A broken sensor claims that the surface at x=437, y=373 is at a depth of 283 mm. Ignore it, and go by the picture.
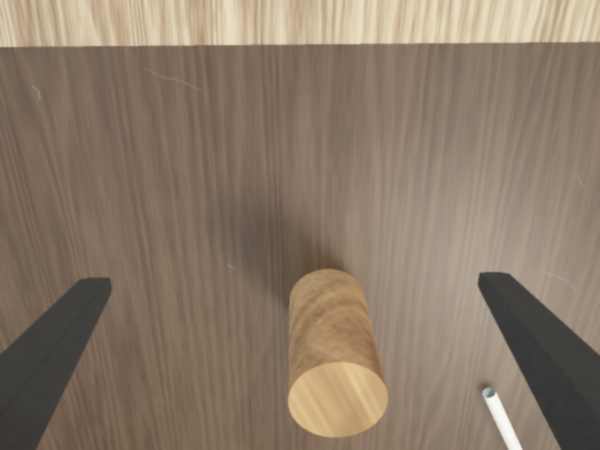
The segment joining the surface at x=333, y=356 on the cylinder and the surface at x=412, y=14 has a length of 119 mm.
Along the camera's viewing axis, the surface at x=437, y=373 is 239 mm out.
